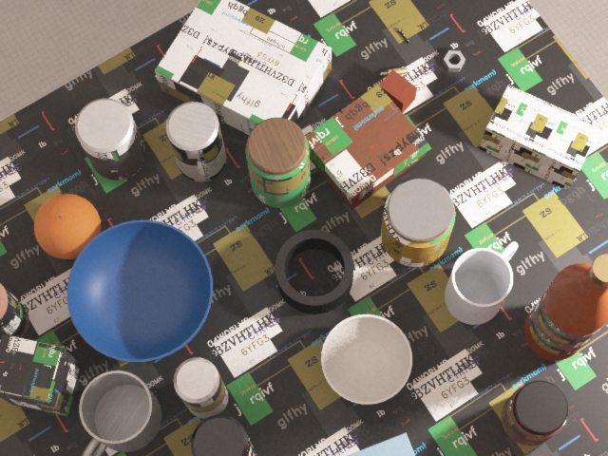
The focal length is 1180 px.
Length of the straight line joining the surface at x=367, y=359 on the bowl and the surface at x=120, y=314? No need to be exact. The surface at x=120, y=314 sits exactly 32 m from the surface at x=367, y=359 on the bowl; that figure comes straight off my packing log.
It looks closer to 32 cm, so I'd double-check that 32 m.

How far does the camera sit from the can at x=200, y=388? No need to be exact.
~135 cm

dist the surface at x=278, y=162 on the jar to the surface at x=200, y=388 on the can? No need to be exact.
~29 cm

